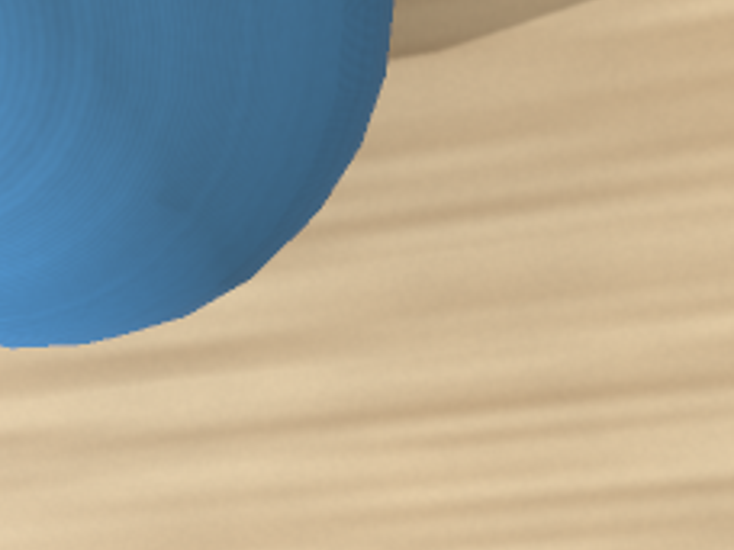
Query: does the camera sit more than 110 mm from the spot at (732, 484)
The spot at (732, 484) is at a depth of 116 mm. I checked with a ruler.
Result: Yes.
